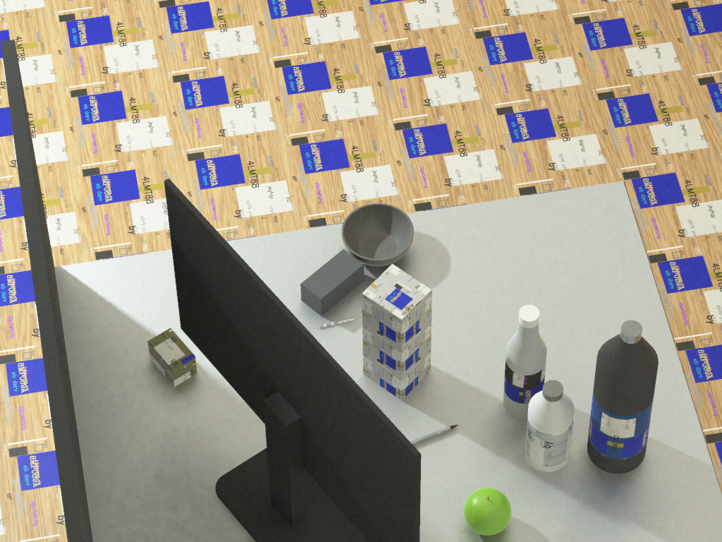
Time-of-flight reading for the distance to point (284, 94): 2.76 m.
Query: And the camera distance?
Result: 2.76 m
